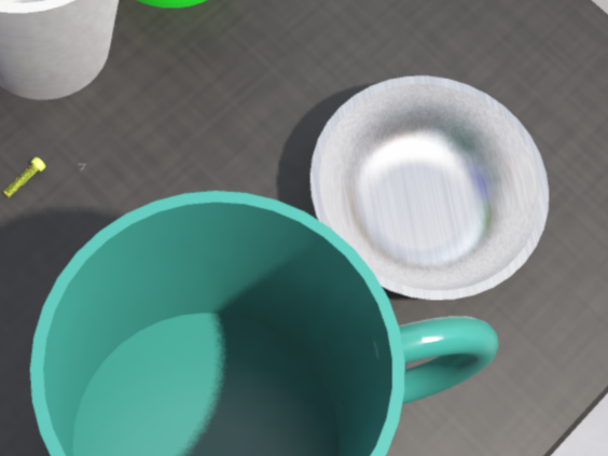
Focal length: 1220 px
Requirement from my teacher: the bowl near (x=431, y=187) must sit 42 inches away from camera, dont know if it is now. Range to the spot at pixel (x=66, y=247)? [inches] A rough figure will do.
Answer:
16 inches
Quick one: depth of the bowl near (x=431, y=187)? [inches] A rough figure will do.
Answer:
17 inches
